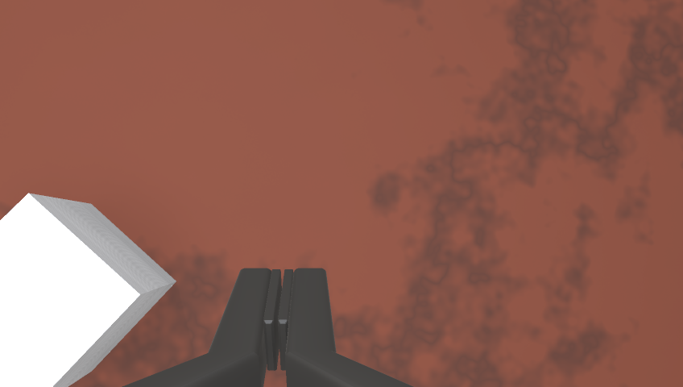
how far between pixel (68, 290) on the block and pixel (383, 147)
15.5 cm
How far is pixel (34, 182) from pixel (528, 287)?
25.3 cm
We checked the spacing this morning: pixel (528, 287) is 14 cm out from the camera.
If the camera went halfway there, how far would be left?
7 cm
